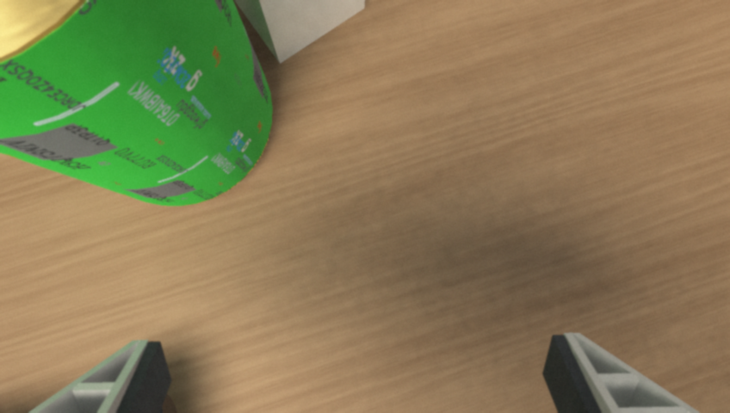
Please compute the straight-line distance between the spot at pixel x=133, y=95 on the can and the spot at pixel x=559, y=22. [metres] 0.163 m
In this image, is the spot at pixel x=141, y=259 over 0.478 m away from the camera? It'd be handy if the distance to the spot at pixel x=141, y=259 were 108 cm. no
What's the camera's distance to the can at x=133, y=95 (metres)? 0.089 m
